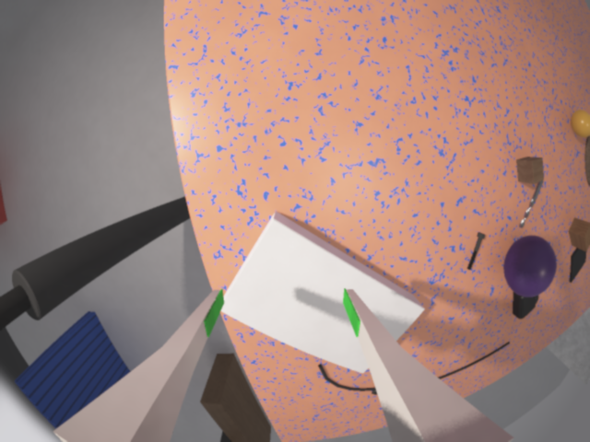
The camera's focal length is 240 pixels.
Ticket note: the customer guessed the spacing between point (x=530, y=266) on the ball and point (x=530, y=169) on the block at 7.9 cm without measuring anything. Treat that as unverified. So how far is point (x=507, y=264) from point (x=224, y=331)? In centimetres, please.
About 125.3 cm.
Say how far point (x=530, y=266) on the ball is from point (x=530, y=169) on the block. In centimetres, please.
About 9.6 cm.
